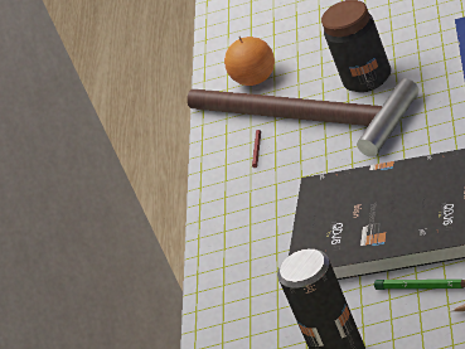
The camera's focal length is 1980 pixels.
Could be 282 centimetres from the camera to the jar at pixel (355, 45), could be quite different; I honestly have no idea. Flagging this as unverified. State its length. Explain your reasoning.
Depth ≈ 234.6 cm
Edge pixels: (340, 3), (371, 89)
Apparent size = √((371 - 340)² + (89 - 3)²) = 91 px
Real size = depth · apparent size / focal length = 234.6 · 91 / 1980 = 10.8 cm
